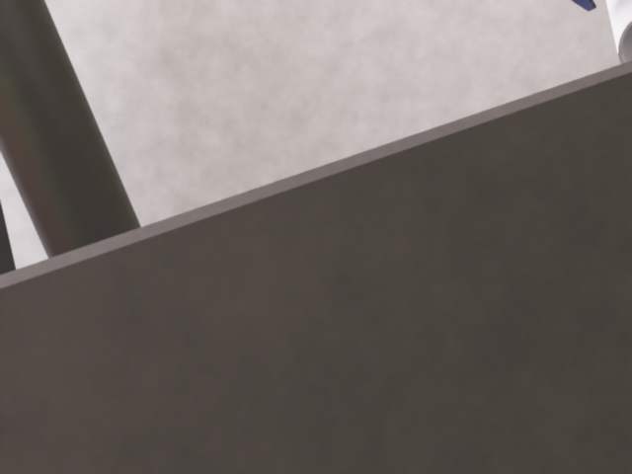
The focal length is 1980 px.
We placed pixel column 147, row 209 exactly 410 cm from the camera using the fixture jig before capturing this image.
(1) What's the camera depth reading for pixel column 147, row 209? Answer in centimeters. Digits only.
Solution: 410
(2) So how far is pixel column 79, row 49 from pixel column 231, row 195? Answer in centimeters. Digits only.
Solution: 45
